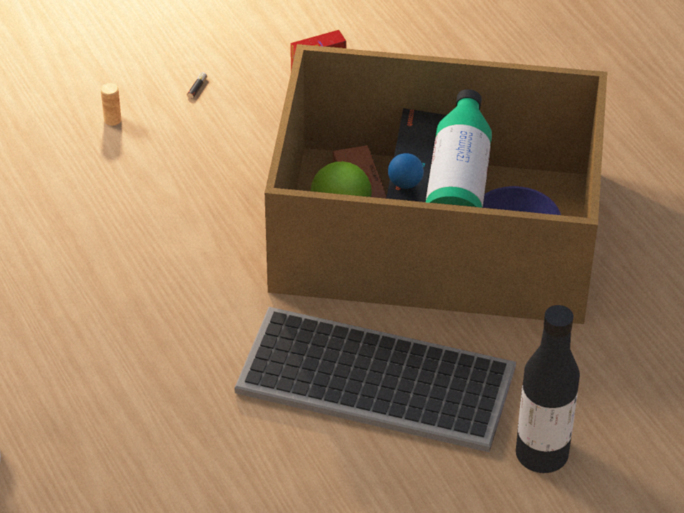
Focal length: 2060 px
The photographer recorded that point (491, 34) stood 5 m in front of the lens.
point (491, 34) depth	5 m
